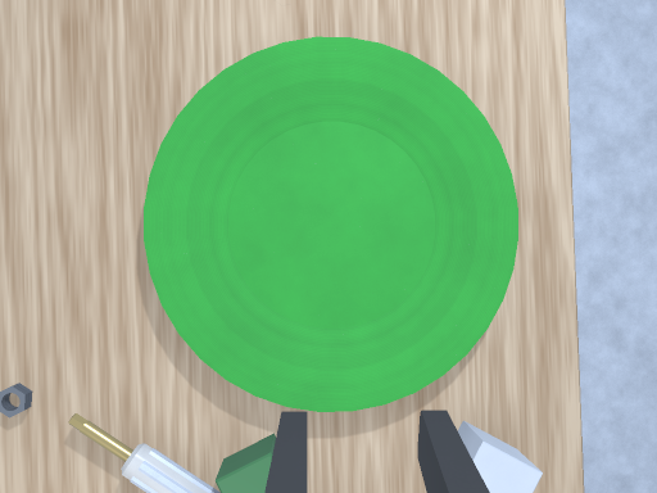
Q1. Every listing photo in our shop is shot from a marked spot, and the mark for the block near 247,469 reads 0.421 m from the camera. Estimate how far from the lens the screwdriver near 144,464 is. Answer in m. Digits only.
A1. 0.437

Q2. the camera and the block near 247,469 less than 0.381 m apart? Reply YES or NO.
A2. NO

